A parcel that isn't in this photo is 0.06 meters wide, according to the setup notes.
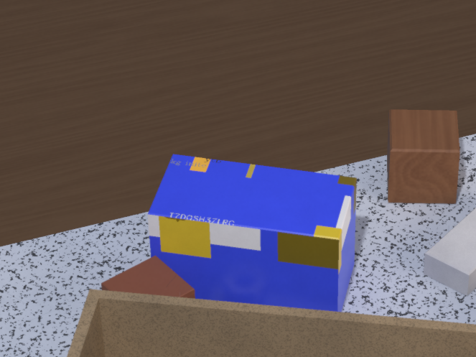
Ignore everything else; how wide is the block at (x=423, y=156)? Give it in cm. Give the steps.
Depth: about 120.7 cm
Edges: (387, 156), (459, 157)
Size in pixels = sqrt((459 - 387)^2 + (157 - 156)^2) = 72 px
Focal length: about 1700 px
Actual size = depth * size in pixels / focal length = 120.7 * 72 / 1700 = 5.1 cm
